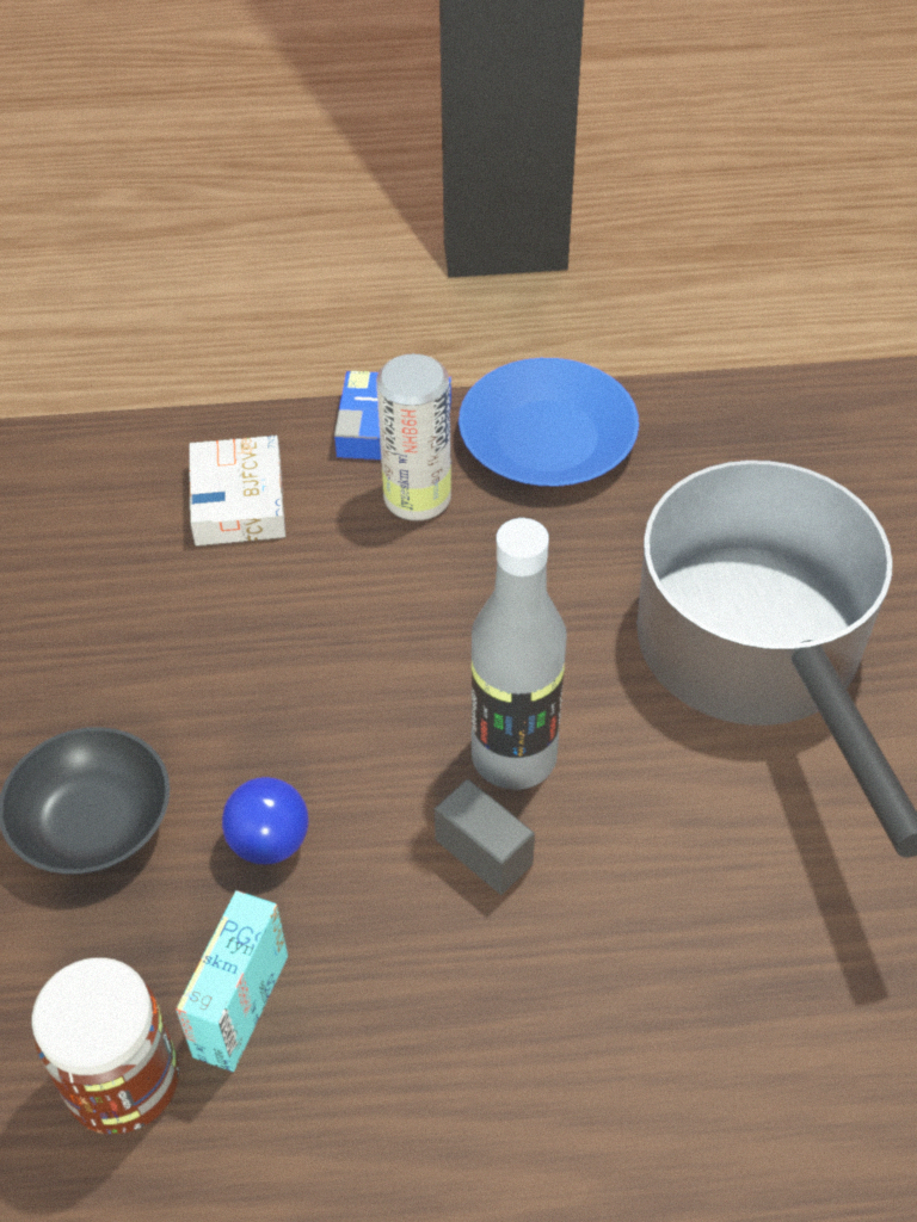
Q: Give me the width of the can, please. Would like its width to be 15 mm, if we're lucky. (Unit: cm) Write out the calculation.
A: Depth: about 117.0 cm
Edges: (380, 438), (449, 436)
Size in pixels = sqrt((449 - 380)^2 + (438 - 436)^2) = 69 px
Focal length: about 1570 px
Actual size = depth * size in pixels / focal length = 117.0 * 69 / 1570 = 5.1 cm
